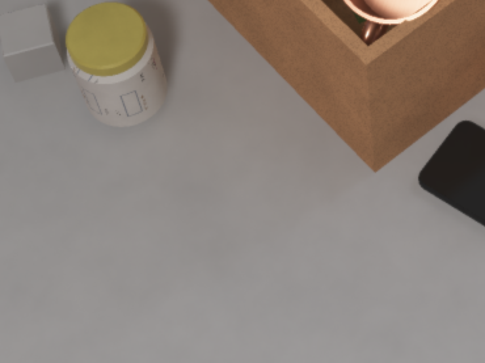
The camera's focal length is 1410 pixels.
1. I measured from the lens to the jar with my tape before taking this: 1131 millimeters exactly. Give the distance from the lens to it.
1131 millimeters
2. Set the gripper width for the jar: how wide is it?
69 millimeters
